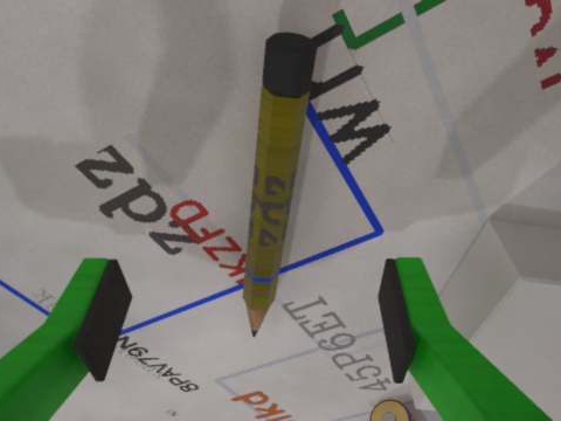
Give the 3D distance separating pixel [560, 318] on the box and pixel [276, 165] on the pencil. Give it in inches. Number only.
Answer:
3.4
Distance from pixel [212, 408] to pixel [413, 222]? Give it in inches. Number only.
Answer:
5.3
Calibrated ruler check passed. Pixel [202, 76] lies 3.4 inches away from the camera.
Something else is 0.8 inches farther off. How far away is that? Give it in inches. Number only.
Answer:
4.2
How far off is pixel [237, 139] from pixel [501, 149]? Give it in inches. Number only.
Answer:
2.4
